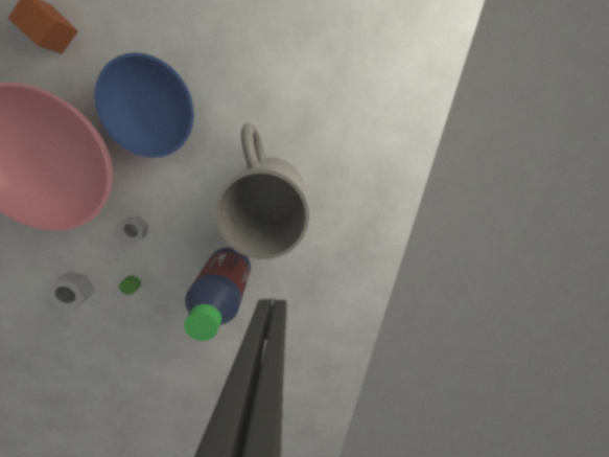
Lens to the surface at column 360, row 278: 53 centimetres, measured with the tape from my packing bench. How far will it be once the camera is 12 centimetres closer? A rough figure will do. It works out to 41 centimetres.
